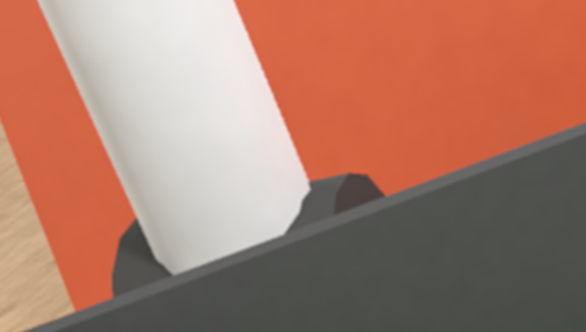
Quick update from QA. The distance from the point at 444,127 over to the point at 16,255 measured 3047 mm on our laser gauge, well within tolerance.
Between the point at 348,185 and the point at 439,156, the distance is 234 mm.
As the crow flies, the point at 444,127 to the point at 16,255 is 3047 mm.
